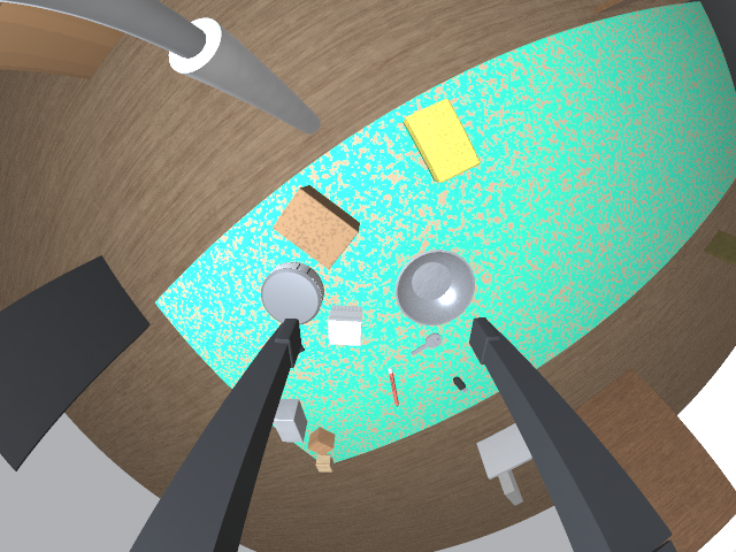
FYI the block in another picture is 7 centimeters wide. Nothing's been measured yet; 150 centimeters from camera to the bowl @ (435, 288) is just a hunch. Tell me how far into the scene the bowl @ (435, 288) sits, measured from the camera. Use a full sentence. The z-distance from the camera to the bowl @ (435, 288) is 41 centimeters.
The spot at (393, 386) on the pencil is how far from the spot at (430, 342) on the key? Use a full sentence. The segment joining the spot at (430, 342) on the key and the spot at (393, 386) on the pencil has a length of 10 centimeters.
